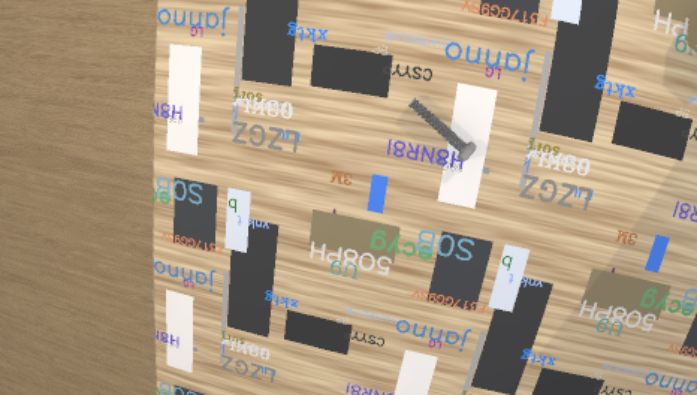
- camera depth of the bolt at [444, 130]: 27.7 centimeters
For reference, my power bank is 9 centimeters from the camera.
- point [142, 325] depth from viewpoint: 158.5 centimeters
